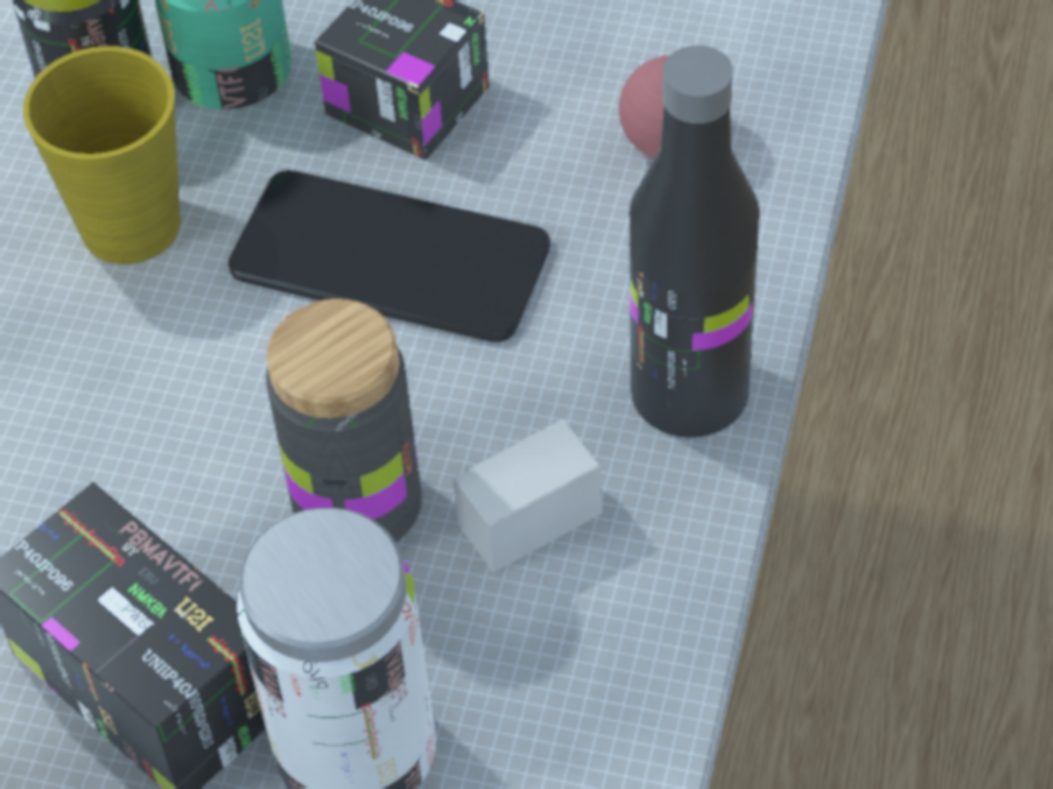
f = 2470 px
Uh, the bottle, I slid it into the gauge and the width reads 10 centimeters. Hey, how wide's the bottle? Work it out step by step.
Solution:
Actual size = 10.0 cm (given)
No estimate is needed, so the answer is 10.0 cm.
